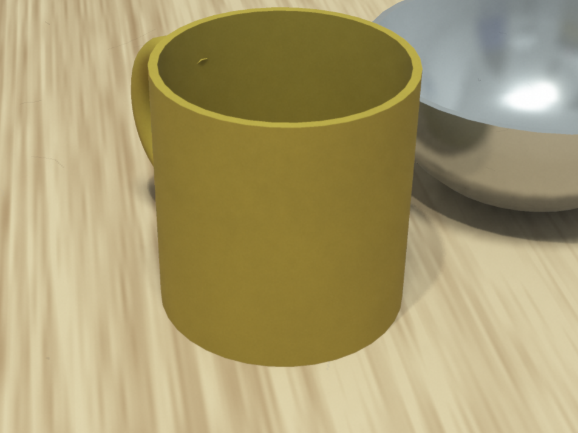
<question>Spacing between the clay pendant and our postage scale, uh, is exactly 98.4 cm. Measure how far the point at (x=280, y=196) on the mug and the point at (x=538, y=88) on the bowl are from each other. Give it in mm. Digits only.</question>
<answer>216</answer>
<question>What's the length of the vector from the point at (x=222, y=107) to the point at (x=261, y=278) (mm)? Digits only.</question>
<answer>82</answer>
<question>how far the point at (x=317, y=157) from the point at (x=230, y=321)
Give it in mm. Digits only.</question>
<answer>69</answer>
